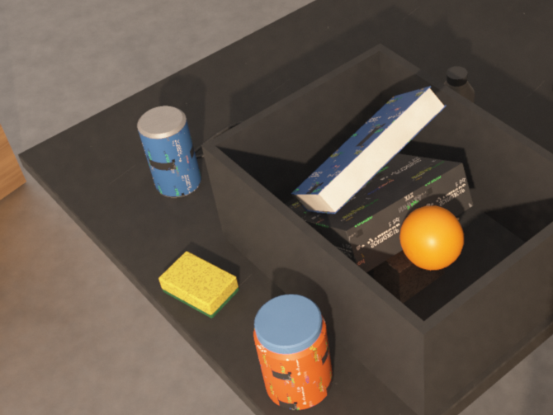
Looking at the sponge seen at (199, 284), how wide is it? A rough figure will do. Around 6 centimetres
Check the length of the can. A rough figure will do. Around 13 centimetres
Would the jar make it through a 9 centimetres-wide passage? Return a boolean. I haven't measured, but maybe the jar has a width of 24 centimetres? True
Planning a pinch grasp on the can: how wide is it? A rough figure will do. Around 6 centimetres
